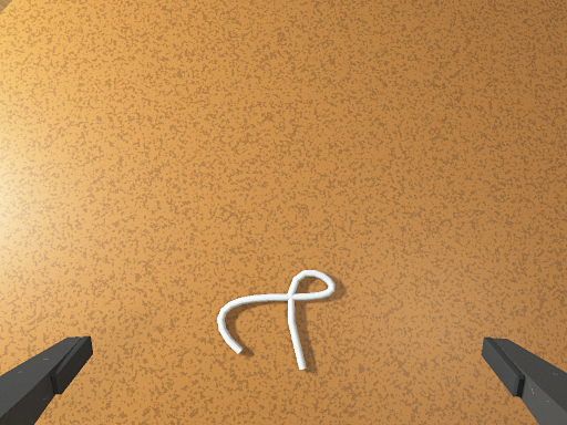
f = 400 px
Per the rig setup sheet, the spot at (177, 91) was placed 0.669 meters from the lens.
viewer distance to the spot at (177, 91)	0.669 meters
